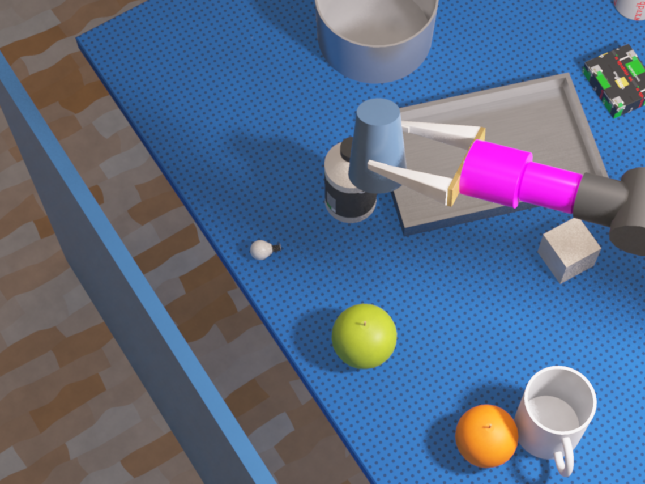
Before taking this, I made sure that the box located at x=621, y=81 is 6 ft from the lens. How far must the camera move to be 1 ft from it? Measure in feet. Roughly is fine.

That would be 5 ft.

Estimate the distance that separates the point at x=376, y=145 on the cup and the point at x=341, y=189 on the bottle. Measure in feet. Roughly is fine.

From the point at x=376, y=145 on the cup to the point at x=341, y=189 on the bottle it is 1 ft.

